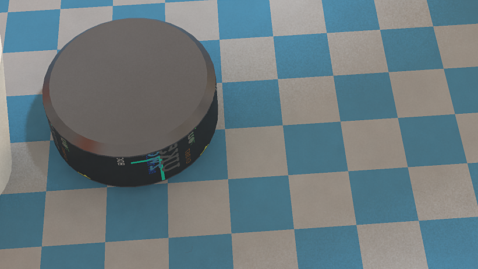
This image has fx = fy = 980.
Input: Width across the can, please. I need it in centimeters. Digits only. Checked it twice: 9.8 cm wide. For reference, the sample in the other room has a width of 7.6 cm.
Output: 9.8
